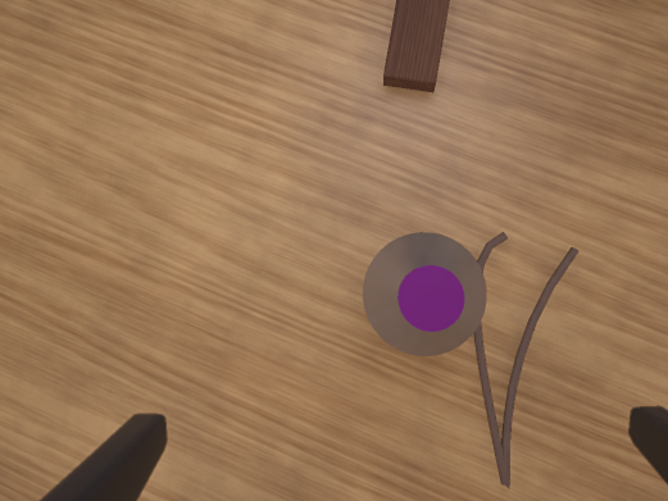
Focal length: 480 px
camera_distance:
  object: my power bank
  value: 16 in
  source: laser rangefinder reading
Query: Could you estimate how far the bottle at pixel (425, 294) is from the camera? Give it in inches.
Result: 8.6 in
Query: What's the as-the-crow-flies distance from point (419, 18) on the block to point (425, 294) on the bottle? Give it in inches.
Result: 9.5 in
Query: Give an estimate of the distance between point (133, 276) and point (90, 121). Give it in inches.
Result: 5.3 in
